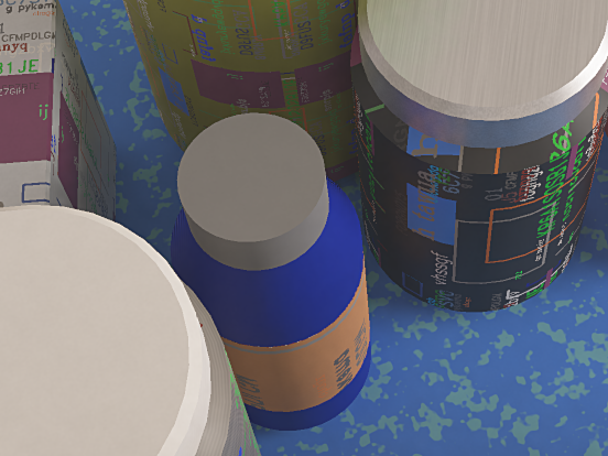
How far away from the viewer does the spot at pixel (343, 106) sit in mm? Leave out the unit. 346
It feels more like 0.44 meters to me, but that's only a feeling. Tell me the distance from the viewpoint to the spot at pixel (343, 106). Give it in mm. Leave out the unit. 346
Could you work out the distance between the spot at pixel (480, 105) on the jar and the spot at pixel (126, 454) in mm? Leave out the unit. 102
